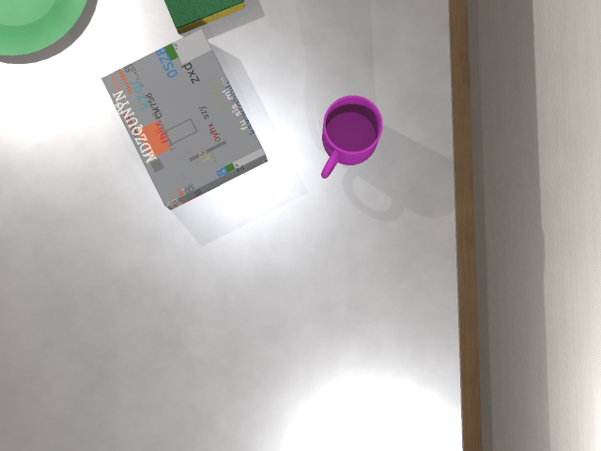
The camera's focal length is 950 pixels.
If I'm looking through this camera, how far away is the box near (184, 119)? 1.31 m
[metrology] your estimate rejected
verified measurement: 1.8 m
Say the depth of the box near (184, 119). 1.8 m
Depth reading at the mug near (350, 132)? 1.87 m
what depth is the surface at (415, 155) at 1.88 m
